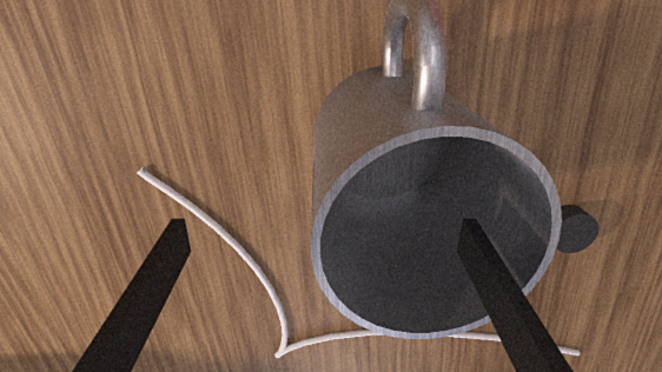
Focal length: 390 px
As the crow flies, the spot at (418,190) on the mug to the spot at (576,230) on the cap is 0.106 m.
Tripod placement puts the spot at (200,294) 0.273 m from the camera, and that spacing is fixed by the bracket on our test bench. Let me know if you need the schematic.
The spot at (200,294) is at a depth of 0.273 m.
